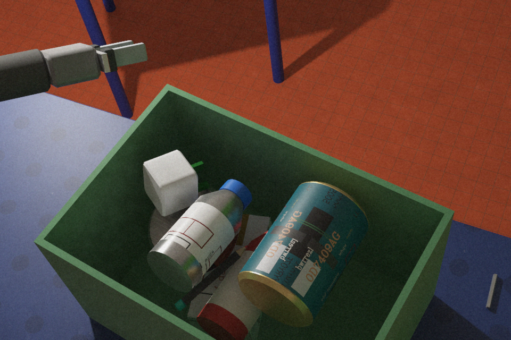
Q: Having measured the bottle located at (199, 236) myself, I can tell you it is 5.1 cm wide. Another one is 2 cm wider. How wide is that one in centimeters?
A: It works out to 7.1 cm.
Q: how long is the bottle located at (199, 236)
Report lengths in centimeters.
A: The true length of the bottle located at (199, 236), not its pixel size, is 12.4 cm.
